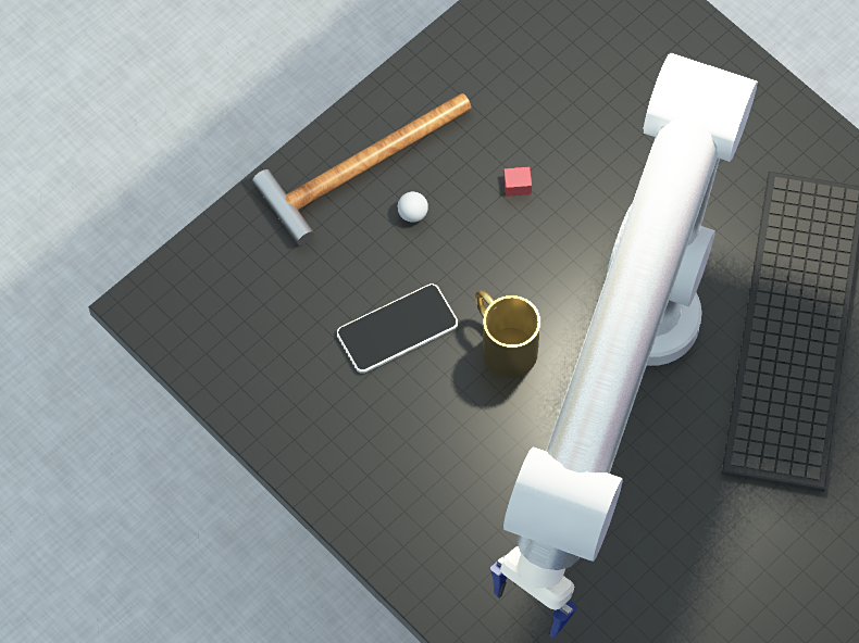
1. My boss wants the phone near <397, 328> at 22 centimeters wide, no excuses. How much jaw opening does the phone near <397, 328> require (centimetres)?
7 centimeters
